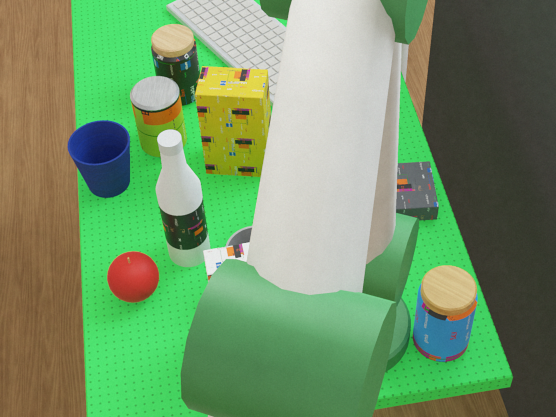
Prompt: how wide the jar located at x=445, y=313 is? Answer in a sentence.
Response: The width of the jar located at x=445, y=313 is 7.1 centimeters.

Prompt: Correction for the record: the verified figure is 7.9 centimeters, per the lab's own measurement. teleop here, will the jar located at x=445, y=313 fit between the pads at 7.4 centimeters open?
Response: No.

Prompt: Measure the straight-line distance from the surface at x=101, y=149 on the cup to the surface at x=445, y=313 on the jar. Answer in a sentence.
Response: The surface at x=101, y=149 on the cup and the surface at x=445, y=313 on the jar are 67 centimeters apart.

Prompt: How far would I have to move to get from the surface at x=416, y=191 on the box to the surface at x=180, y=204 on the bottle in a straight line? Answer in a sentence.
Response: Between the surface at x=416, y=191 on the box and the surface at x=180, y=204 on the bottle, the distance is 39.9 centimeters.

